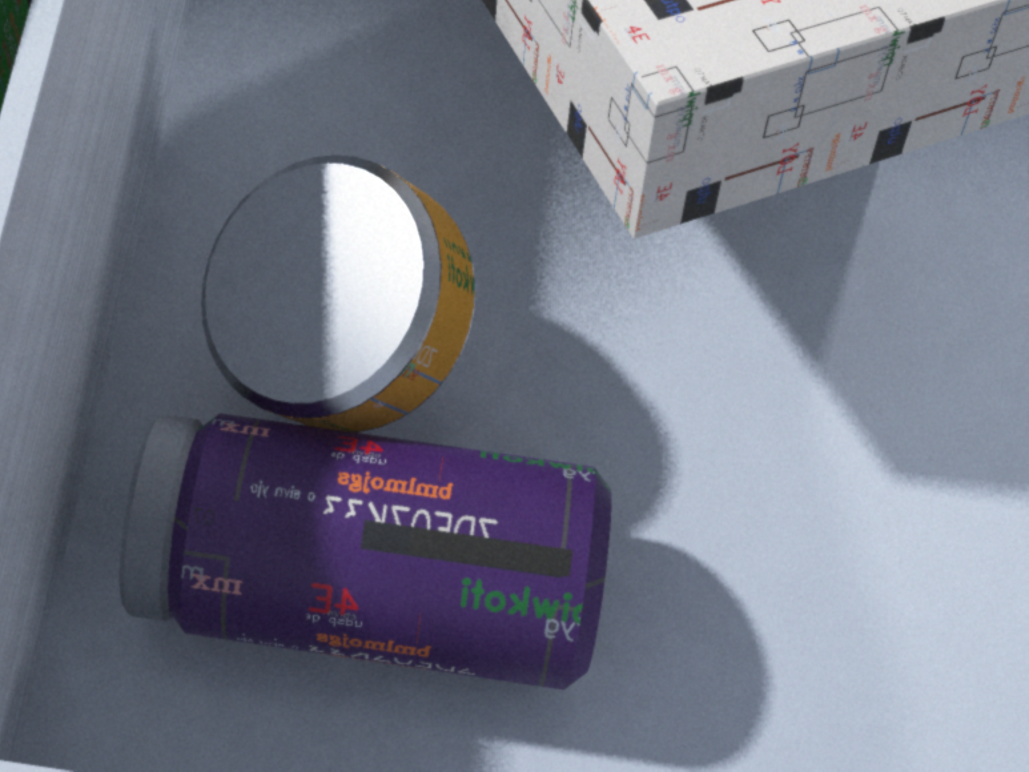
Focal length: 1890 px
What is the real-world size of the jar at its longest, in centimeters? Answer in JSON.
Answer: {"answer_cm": 14.4}
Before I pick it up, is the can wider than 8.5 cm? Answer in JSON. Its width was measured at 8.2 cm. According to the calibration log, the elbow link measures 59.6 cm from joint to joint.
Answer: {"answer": false}
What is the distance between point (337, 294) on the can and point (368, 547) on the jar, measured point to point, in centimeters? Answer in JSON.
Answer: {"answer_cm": 7.4}
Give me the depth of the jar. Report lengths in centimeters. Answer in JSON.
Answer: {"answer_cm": 52.5}
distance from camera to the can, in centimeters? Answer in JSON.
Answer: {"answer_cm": 54.7}
